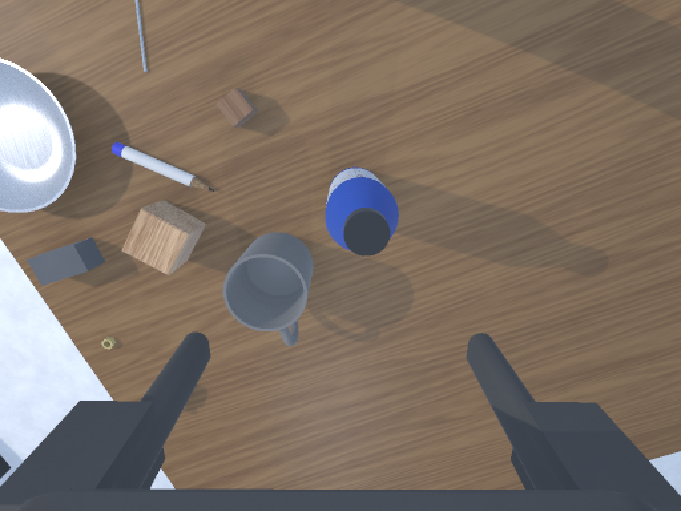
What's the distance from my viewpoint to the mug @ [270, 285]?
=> Approx. 44 cm.
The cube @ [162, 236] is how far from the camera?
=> Approx. 37.2 cm.
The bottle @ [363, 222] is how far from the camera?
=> Approx. 23.7 cm.
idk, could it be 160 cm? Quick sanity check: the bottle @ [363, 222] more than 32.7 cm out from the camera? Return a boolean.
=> False
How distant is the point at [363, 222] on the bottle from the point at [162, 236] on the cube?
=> Approx. 23.5 cm.
